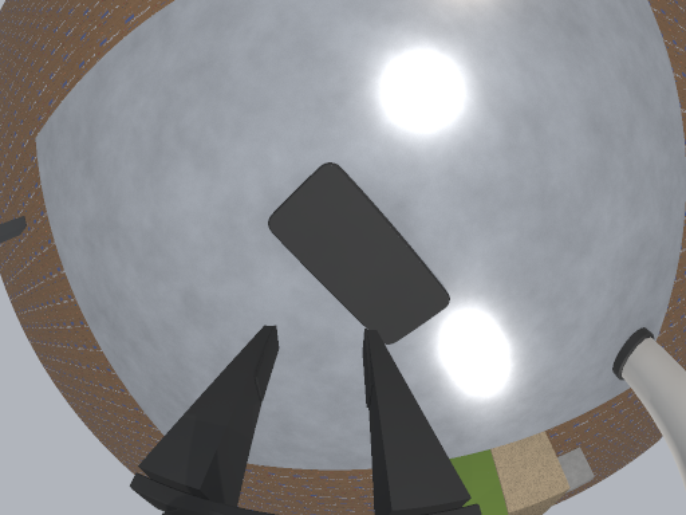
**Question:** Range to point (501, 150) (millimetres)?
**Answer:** 184 mm

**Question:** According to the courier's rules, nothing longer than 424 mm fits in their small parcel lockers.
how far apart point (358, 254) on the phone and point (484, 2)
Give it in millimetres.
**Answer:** 256 mm

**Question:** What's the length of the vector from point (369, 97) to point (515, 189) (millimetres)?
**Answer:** 141 mm

